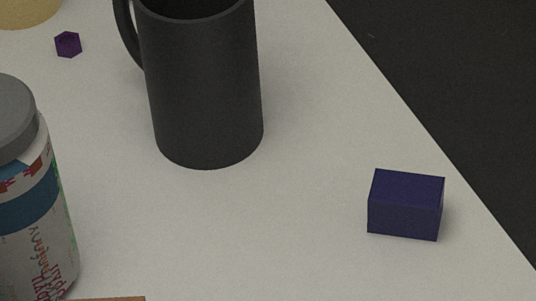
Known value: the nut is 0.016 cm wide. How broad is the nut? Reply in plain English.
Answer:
0.016 cm can't be right. It looks like about 0.016 meters.
